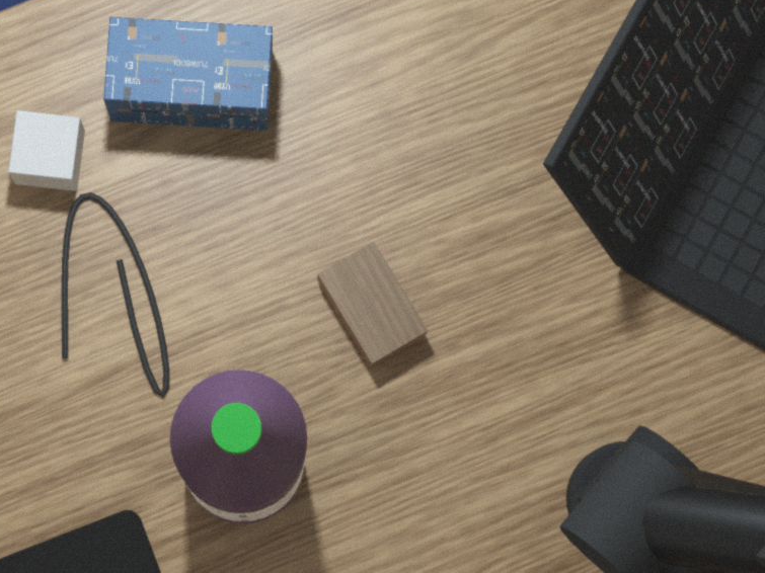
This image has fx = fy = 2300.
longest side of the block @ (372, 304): 0.08 metres
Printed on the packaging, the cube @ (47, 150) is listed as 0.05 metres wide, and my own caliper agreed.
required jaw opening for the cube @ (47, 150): 0.05 metres
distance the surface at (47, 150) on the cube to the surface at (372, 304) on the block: 0.26 metres
